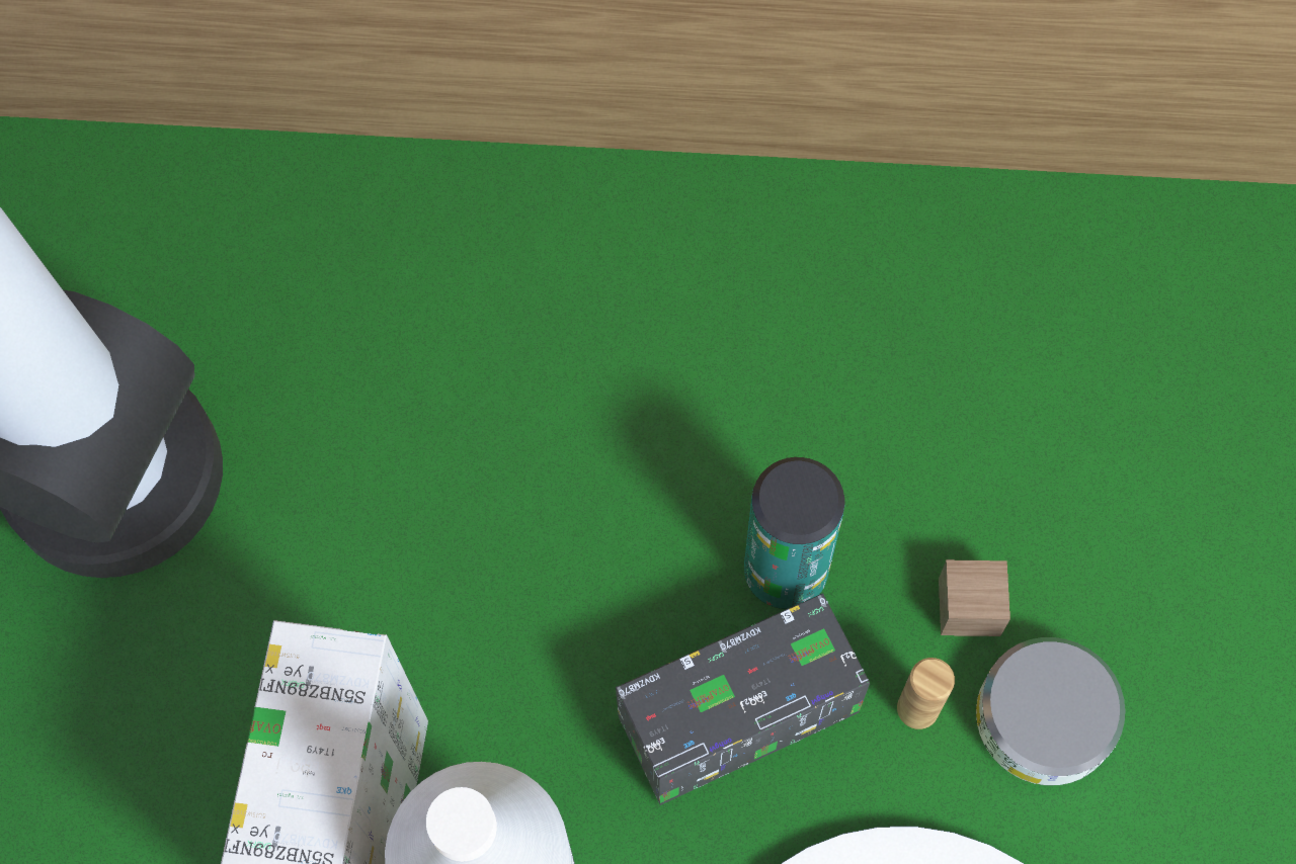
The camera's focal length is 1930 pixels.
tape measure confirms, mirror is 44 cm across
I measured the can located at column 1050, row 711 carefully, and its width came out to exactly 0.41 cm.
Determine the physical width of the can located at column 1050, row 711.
0.41 cm can't be right. It looks like about 8.4 cm.

